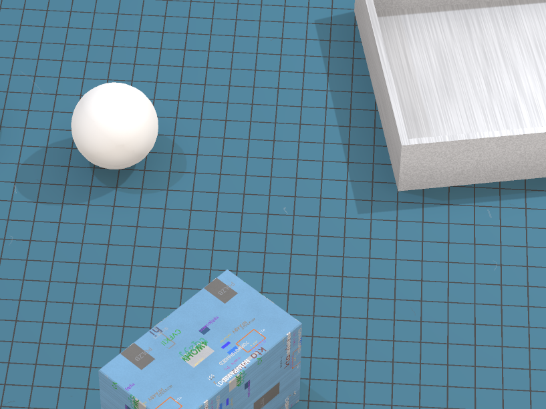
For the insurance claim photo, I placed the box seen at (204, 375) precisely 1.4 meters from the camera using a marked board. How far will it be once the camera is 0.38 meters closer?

1.02 meters

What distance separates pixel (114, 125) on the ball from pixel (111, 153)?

0.02 meters

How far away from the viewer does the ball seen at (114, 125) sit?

1.59 meters

